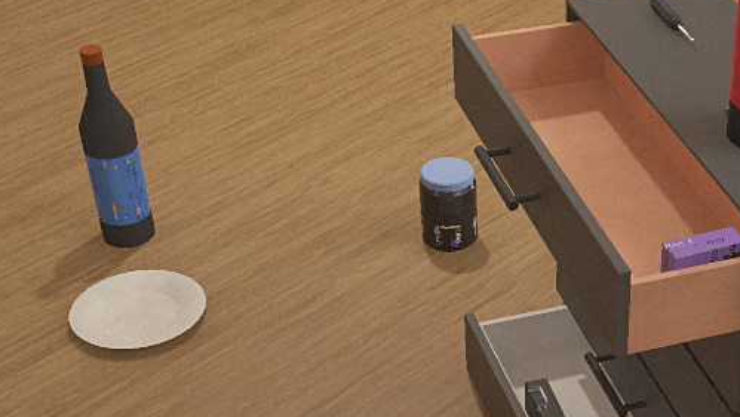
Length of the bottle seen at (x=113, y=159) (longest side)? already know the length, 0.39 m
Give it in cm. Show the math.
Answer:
True span ≈ 39.0 cm (as stated)
No estimate is needed, so the answer is 39.0 cm.
